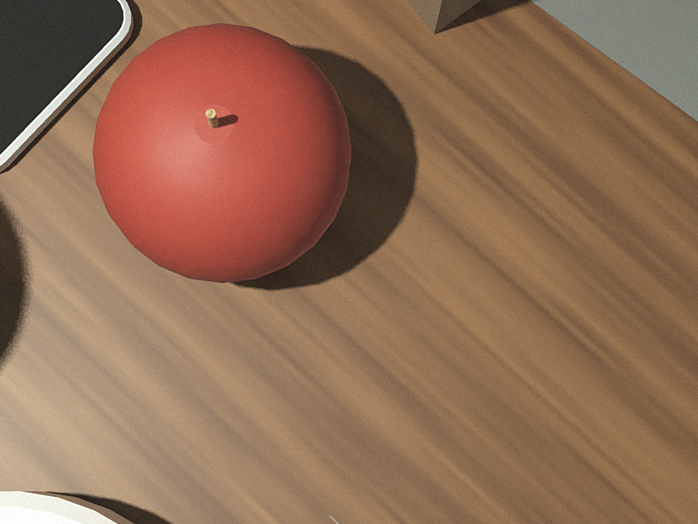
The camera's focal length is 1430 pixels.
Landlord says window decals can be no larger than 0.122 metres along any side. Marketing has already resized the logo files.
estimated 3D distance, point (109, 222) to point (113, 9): 0.064 metres
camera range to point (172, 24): 0.437 metres
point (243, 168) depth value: 0.365 metres
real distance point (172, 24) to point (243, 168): 0.091 metres
